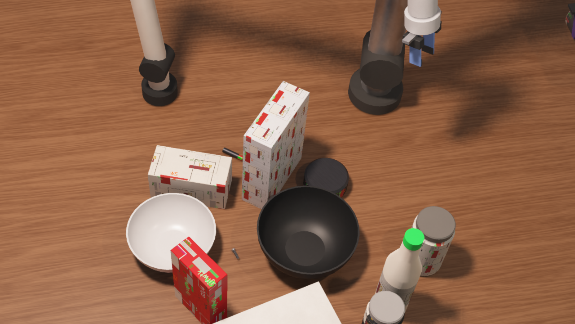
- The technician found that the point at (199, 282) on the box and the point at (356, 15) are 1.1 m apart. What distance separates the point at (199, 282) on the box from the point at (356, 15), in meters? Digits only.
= 1.1
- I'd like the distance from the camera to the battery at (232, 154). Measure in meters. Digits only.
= 2.1
